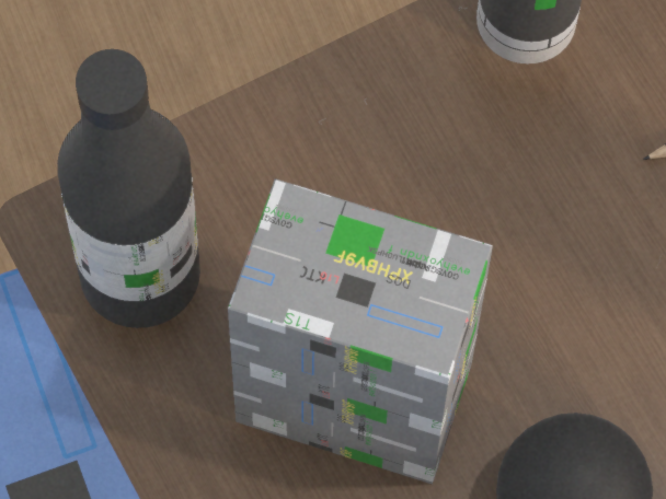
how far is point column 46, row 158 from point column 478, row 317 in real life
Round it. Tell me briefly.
Roughly 1.2 meters.
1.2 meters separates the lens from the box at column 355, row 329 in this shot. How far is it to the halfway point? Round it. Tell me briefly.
Going by the figure you gave, it's 0.6 meters.
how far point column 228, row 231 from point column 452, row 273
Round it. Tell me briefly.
I get 0.2 meters.
